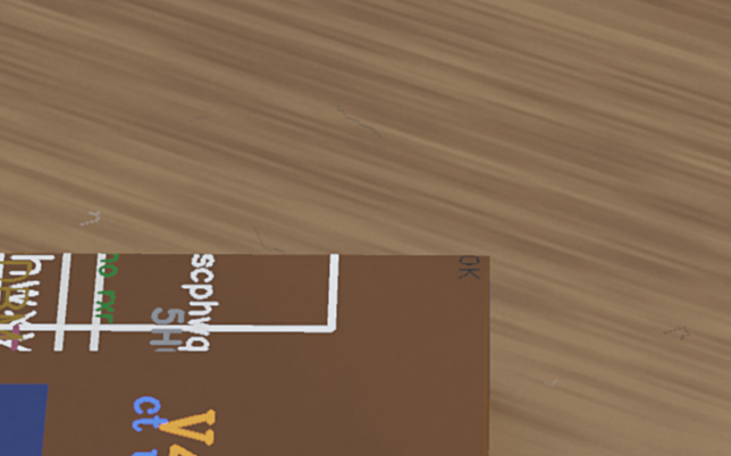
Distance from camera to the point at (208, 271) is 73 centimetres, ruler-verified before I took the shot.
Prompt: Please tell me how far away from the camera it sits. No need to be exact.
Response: 73 centimetres

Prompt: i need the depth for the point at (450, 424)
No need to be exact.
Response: 71 centimetres

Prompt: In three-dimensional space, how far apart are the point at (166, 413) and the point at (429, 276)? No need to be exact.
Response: 5 centimetres

